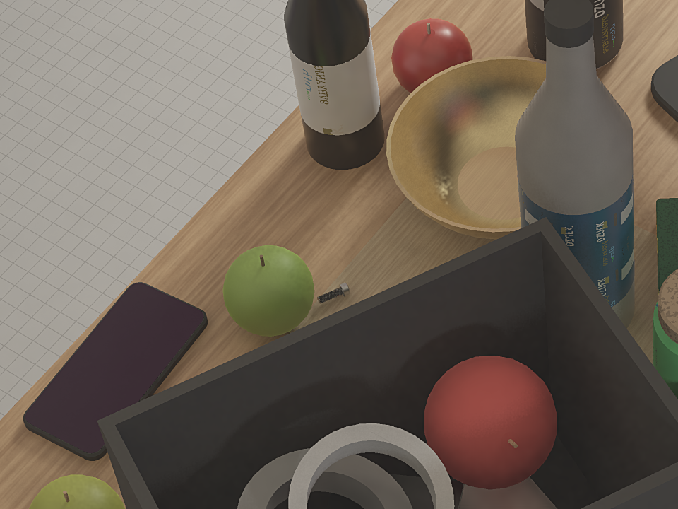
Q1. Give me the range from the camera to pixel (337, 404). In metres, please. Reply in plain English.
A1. Somewhere near 1.47 m.

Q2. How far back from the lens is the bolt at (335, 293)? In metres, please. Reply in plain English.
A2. Roughly 1.69 m.

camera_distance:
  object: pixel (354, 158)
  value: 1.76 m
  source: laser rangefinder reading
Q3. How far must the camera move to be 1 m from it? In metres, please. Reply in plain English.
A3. That comes to 0.76 m.

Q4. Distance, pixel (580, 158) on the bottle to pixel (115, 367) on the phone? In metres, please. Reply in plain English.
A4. I get 0.38 m.

